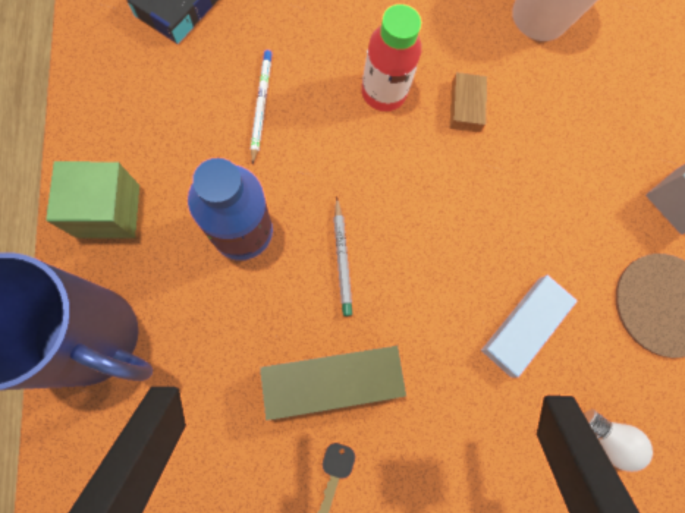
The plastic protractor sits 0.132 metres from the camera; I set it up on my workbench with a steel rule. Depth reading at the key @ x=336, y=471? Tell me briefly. Looks like 0.37 metres.
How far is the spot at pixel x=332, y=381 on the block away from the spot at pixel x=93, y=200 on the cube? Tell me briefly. About 0.226 metres.
